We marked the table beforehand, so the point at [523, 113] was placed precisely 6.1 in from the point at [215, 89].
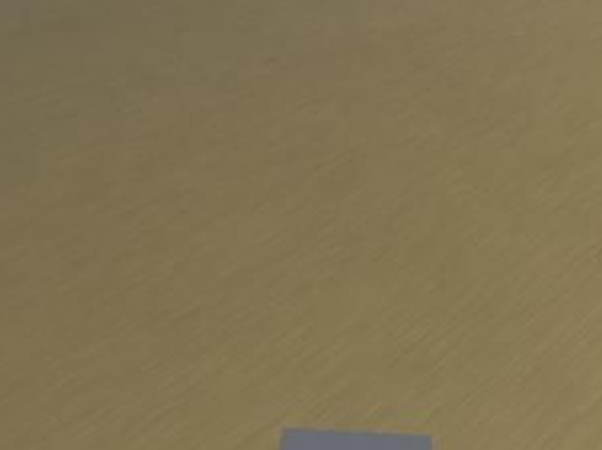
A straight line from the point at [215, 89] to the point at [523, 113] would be 6.1 in long.
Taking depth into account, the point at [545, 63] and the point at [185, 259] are 9 in apart.
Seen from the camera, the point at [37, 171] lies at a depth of 13.9 in.
